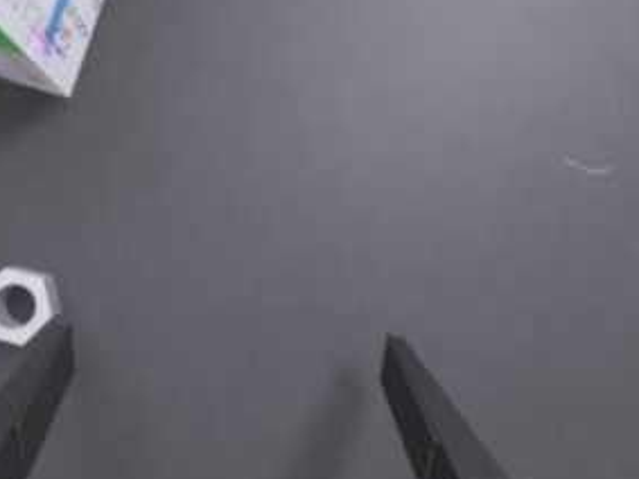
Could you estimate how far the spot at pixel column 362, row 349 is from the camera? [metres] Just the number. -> 0.17
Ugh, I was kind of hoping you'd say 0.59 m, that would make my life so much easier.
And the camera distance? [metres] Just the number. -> 0.17
